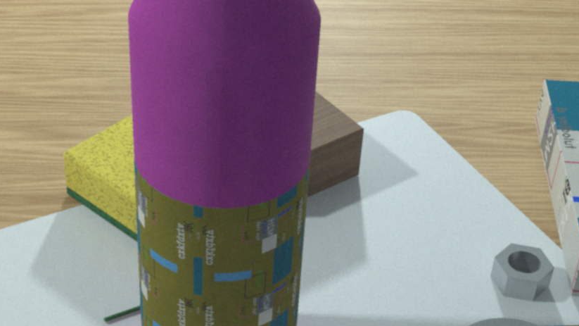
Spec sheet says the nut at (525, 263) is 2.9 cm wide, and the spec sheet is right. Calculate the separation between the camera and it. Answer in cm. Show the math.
Real size = 2.9 cm (from the question)
Opposite edges: (492, 266), (551, 277)
Size in the image = √((551 − 492)² + (277 − 266)²) = 60 px
Focal length ≈ 1170 px
Depth = focal length × real size / size in the image = 1170 × 2.9 / 60 = 56.5 cm
